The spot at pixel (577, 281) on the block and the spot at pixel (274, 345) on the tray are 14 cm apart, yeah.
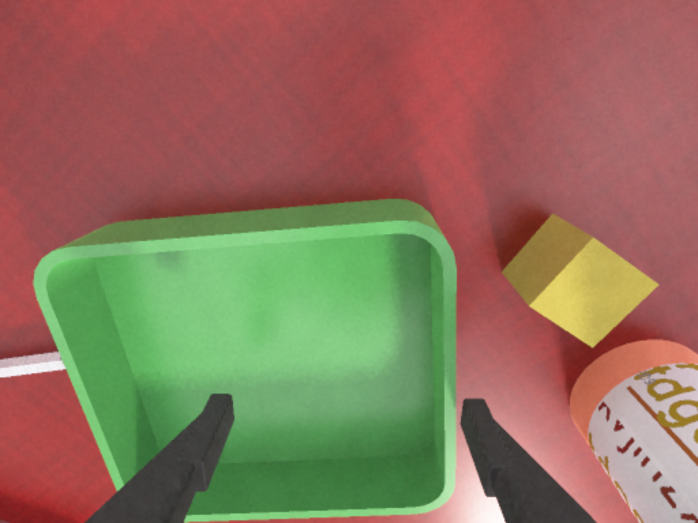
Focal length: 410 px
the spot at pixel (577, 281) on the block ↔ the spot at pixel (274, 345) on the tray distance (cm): 14
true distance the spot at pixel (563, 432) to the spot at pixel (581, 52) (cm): 19.2
